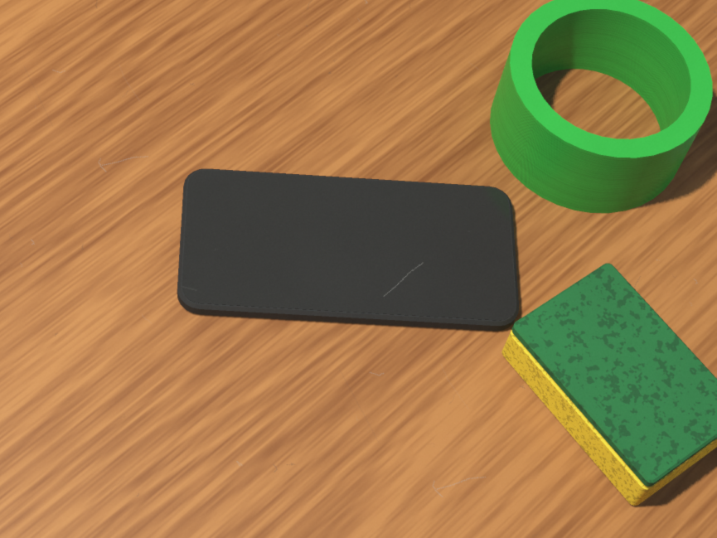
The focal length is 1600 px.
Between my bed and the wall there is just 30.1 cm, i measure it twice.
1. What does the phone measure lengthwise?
Along its longest axis, the phone measures 15.5 cm.
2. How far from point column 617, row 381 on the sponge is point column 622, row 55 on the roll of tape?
Taking depth into account, point column 622, row 55 on the roll of tape and point column 617, row 381 on the sponge are 18.7 cm apart.
